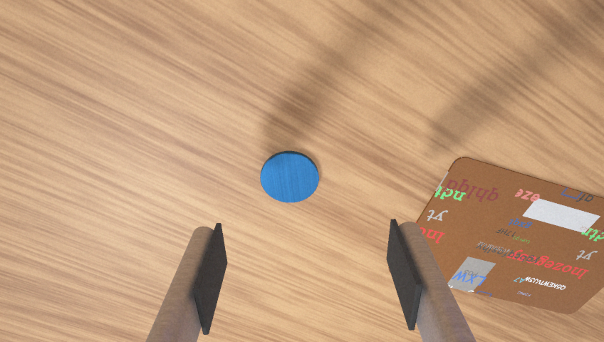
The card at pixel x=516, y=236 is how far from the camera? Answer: 0.125m
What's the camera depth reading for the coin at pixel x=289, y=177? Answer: 0.111m
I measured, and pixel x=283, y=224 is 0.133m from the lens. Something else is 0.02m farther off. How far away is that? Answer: 0.153m
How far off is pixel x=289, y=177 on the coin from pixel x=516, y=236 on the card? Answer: 0.092m
